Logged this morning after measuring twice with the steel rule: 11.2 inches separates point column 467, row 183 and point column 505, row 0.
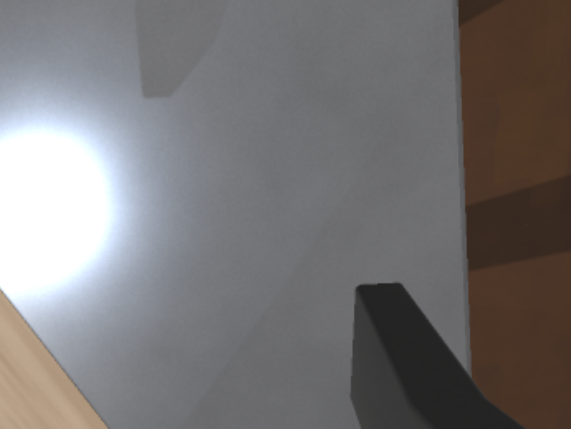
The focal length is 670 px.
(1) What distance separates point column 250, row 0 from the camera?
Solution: about 7 inches
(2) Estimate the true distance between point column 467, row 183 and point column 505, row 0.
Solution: 11.2 inches
